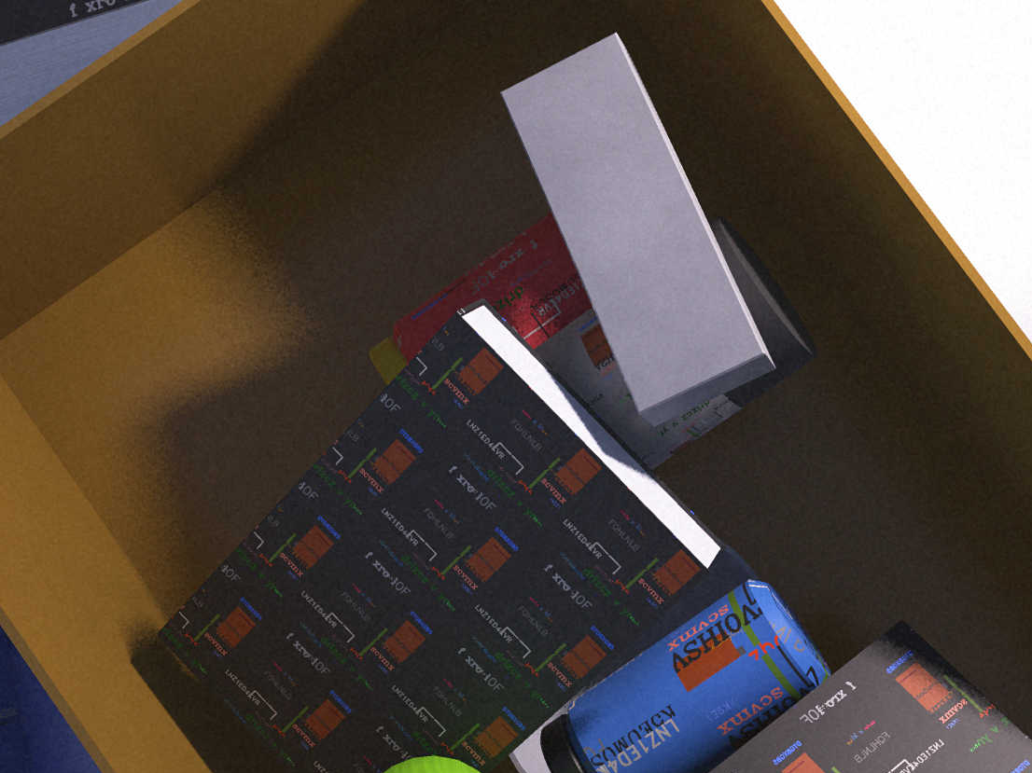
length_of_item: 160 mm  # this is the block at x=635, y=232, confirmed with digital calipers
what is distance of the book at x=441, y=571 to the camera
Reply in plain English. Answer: 685 mm from the camera.
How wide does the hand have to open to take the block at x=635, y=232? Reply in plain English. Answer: 57 mm
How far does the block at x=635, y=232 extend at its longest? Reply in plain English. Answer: From what you told me, 160 mm.
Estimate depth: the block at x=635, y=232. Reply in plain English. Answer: It's 669 mm away.
